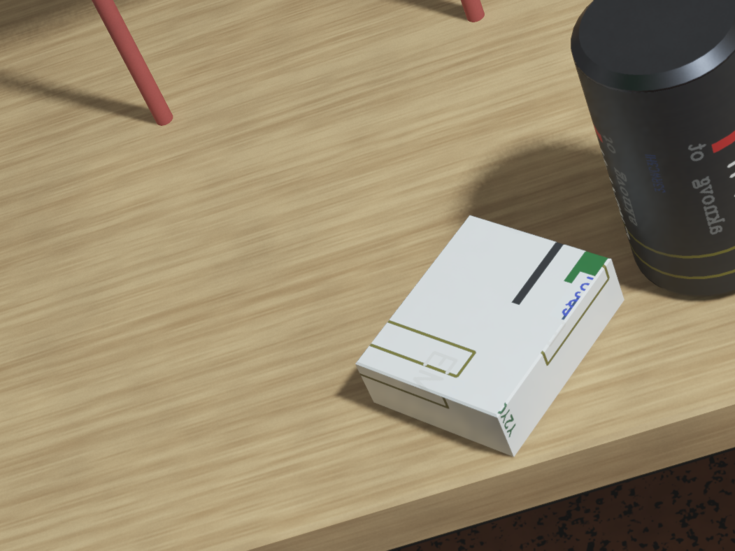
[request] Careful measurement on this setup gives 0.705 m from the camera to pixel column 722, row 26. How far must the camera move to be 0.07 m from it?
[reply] 0.635 m
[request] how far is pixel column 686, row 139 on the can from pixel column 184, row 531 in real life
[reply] 0.255 m
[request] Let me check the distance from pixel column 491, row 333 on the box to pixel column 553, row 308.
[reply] 0.026 m
